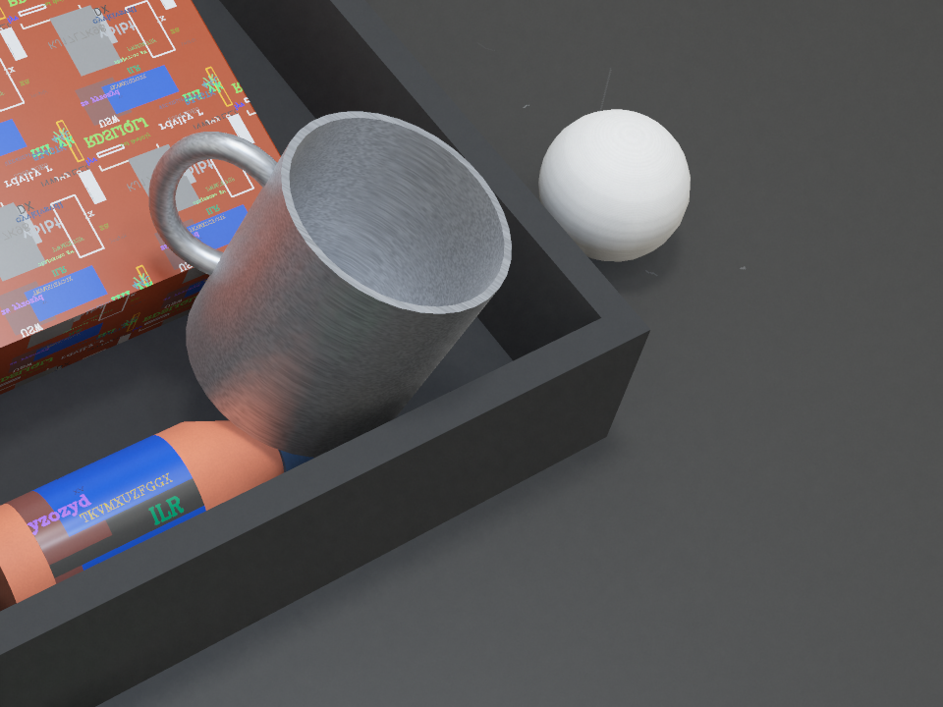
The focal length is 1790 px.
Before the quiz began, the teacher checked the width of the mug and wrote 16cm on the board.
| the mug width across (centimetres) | 16 |
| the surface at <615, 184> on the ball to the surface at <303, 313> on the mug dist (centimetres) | 24.8 |
